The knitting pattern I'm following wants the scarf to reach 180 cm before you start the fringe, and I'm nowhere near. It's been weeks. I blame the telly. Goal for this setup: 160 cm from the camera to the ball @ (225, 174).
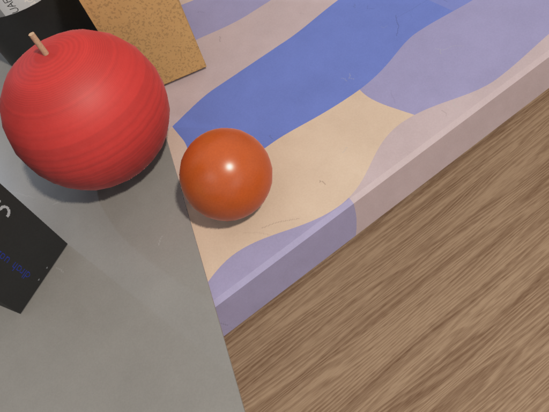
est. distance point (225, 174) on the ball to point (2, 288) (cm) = 10.8
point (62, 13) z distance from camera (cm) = 31.7
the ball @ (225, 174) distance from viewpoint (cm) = 20.3
